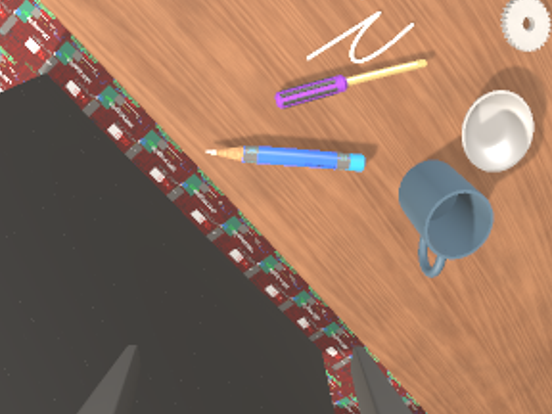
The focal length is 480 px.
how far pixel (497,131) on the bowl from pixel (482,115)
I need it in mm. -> 25 mm
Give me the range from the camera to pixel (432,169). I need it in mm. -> 443 mm
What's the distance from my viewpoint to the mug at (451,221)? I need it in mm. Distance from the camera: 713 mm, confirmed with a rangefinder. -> 713 mm
